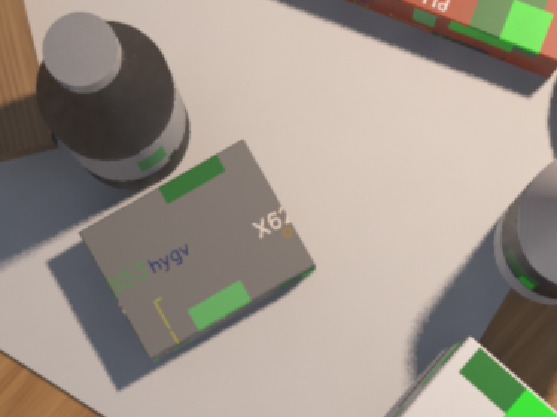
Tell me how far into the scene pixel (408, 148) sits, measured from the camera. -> 103.5 cm
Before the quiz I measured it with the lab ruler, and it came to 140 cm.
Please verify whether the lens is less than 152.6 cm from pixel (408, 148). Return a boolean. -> true
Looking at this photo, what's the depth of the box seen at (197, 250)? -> 134.7 cm
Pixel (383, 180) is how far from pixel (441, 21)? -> 11.9 cm
